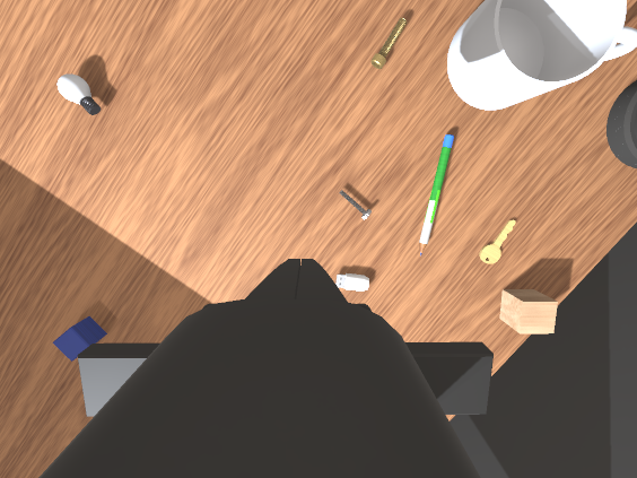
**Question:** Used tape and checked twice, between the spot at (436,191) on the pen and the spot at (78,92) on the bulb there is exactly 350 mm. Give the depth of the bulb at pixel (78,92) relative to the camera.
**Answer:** About 270 mm.

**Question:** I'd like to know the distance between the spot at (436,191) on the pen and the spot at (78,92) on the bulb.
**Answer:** 350 mm.

